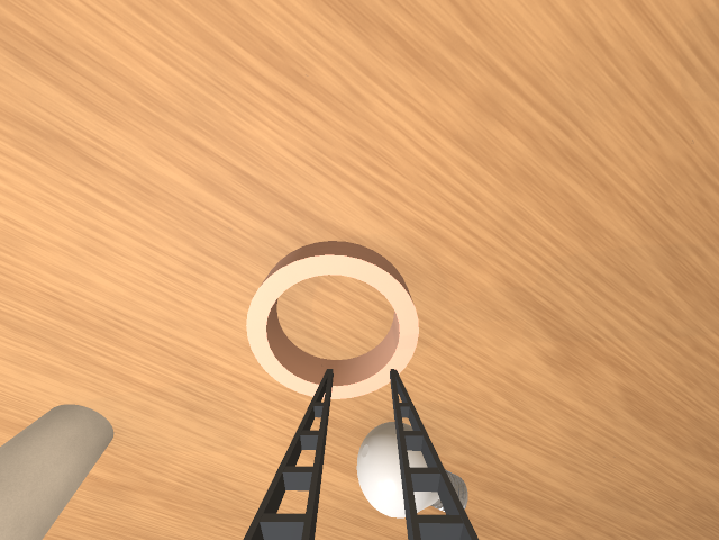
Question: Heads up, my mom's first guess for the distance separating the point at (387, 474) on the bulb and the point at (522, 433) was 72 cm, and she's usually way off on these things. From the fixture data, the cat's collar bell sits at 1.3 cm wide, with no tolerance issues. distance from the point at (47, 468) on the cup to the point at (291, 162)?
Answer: ~24 cm

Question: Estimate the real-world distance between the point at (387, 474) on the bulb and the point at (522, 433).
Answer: ~13 cm

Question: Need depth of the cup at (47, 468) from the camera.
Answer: ~18 cm

